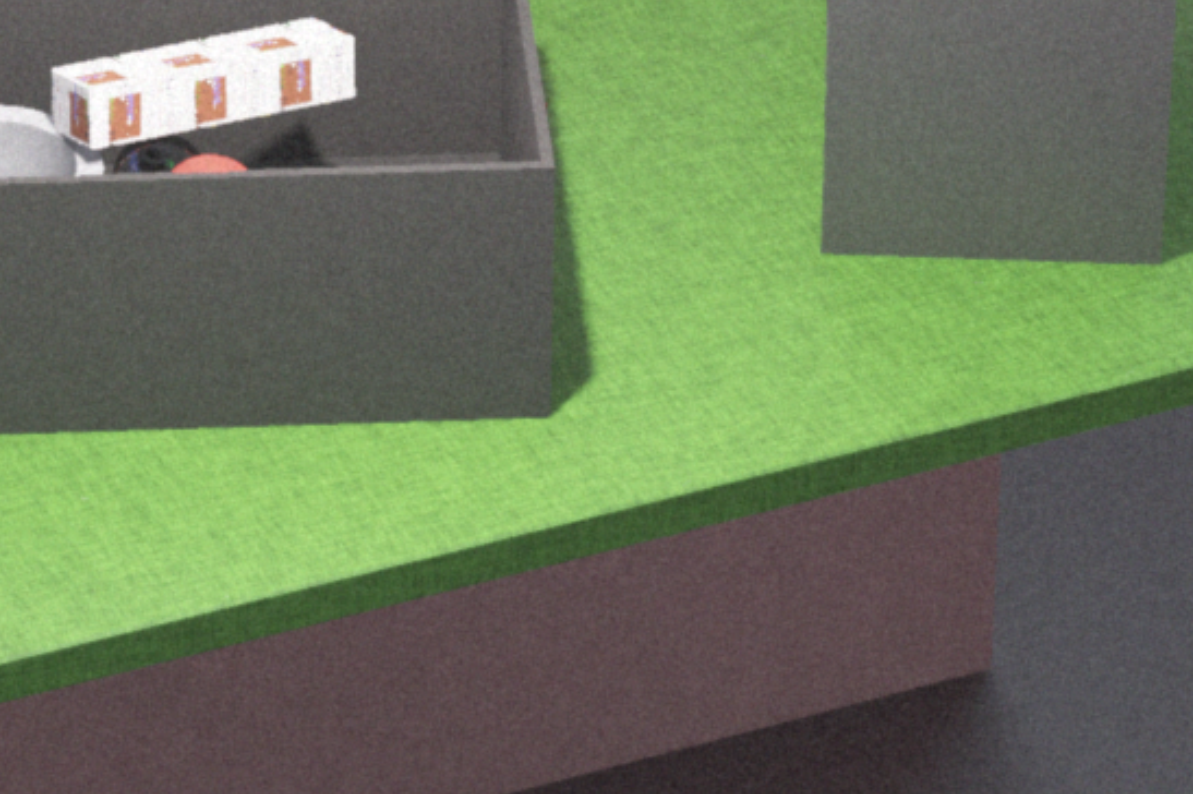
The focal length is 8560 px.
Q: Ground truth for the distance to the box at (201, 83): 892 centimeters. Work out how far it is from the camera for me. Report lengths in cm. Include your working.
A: Depth = 892.0 cm, as given
No estimate is needed, so the answer is 892.0 cm.
